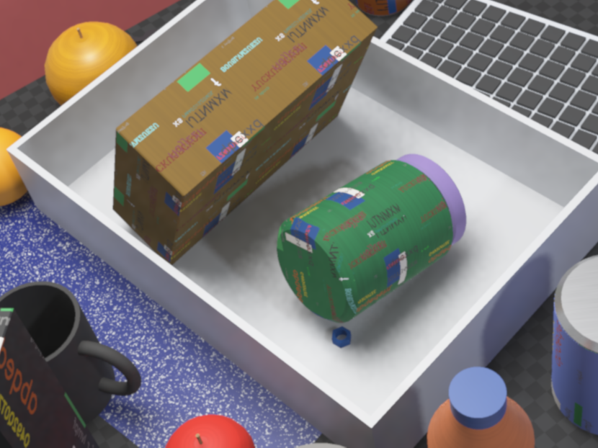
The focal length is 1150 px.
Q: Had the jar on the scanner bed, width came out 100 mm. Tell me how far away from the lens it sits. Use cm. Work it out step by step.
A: Real size = 10.0 cm (as stated)
Edge pixels: (340, 187), (403, 282)
Size in the image = sqrt((403 - 340)^2 + (282 - 187)^2) = 114 px
Depth = focal length * real size / size in the image = 1150 * 10.0 / 114 = 100.9 cm
